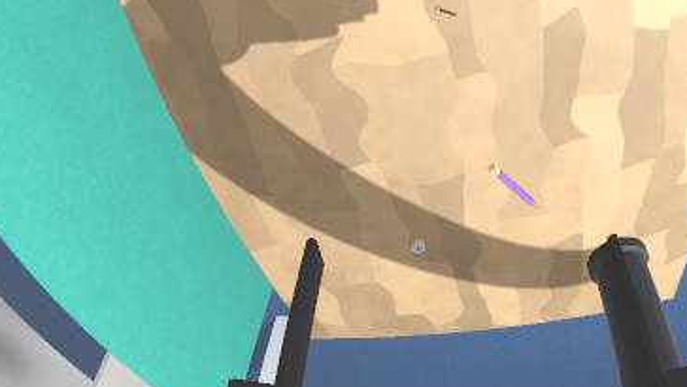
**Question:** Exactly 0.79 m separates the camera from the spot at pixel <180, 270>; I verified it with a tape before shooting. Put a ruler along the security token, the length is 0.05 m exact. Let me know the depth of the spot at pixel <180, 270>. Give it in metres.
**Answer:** 0.79

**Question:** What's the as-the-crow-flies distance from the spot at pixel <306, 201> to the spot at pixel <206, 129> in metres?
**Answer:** 0.18

